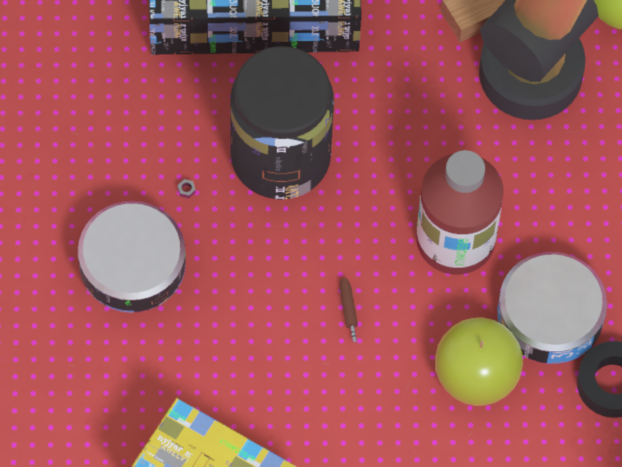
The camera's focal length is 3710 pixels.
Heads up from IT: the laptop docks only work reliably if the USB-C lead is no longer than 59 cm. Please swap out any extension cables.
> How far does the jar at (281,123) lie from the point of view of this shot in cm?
288
